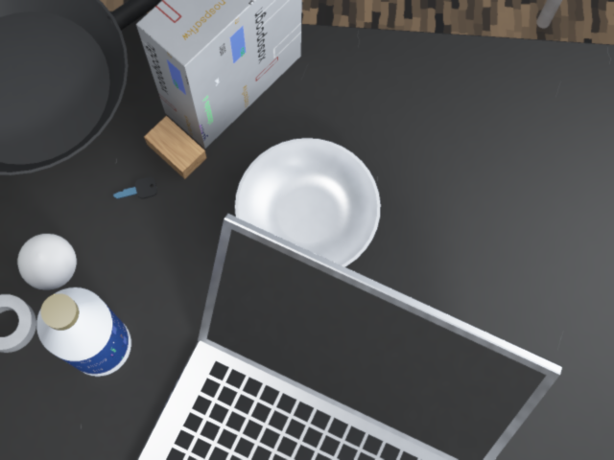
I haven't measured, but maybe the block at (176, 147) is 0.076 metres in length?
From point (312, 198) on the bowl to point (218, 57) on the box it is 0.205 metres.
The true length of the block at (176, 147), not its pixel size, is 0.063 metres.
